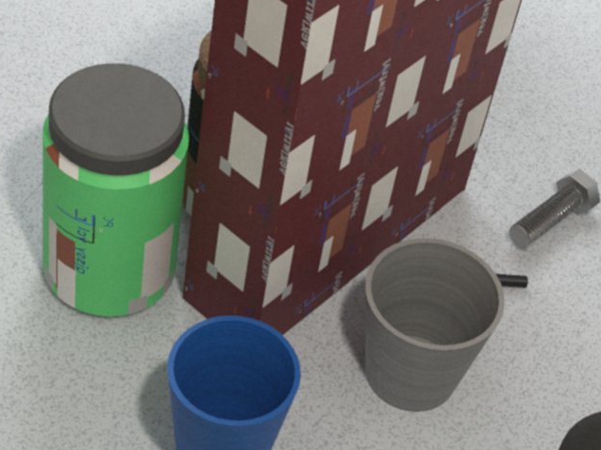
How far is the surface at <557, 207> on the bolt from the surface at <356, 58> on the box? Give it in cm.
Close to 26 centimetres.
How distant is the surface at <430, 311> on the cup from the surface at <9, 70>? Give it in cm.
Roughly 32.1 centimetres.
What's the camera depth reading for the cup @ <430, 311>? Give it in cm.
About 92.4 centimetres.
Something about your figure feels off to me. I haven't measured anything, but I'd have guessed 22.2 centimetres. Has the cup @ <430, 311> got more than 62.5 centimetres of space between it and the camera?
Yes
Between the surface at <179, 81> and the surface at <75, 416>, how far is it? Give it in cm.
They're about 26.5 centimetres apart.
